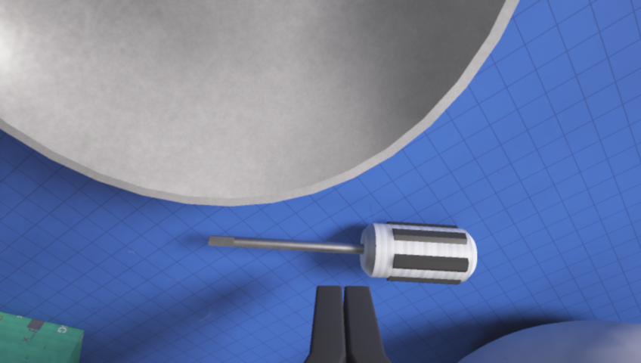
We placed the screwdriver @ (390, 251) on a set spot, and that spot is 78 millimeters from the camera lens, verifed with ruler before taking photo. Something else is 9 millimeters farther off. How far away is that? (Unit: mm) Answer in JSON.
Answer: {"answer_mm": 87}
